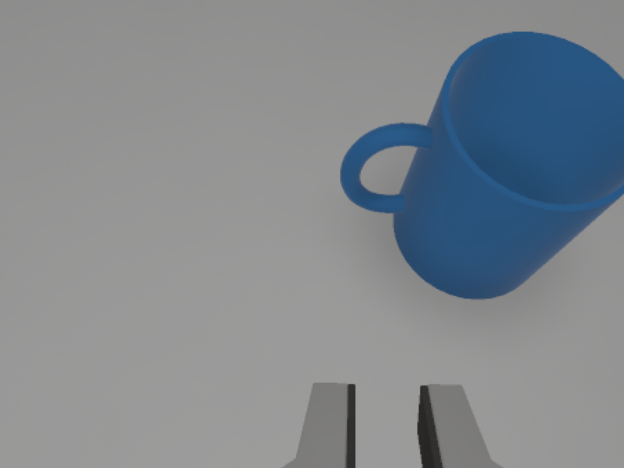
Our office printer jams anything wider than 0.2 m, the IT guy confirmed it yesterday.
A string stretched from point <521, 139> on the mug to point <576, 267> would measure 0.08 m.
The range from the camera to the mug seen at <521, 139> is 0.32 m.
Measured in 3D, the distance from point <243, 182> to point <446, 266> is 0.13 m.
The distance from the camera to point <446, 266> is 0.3 m.
